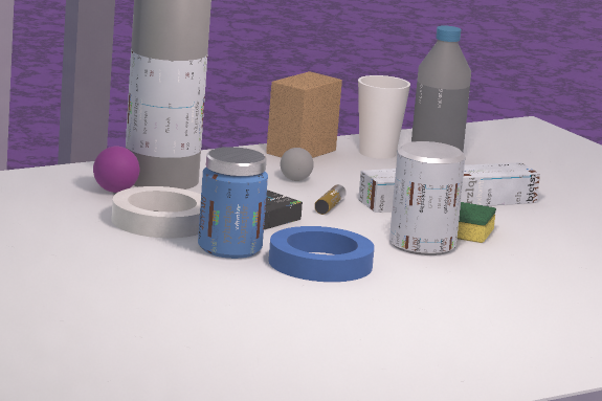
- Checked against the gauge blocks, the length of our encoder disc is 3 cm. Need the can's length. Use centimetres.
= 12
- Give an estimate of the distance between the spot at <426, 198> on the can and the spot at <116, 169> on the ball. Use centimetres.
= 37
